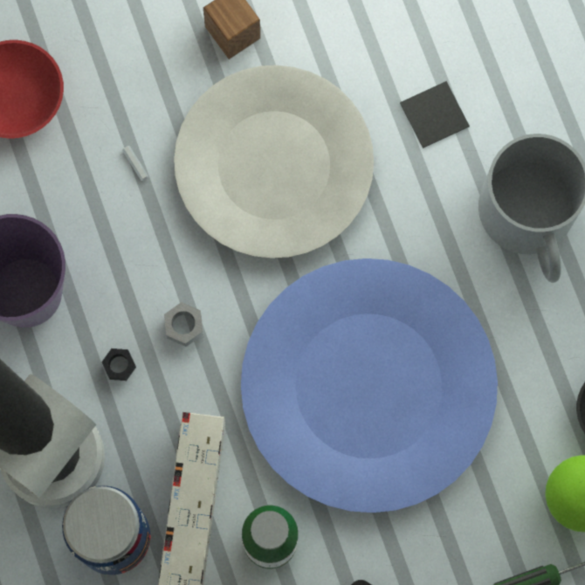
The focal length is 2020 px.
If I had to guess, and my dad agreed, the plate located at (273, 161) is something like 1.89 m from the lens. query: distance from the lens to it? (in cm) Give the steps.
True span ≈ 17.6 cm
Edges: (175, 161), (373, 161)
Span in pixels = 373 - 175 = 198 px
Depth = focal length * true span / span in pixels = 2020 * 17.6 / 198 = 179.6 cm
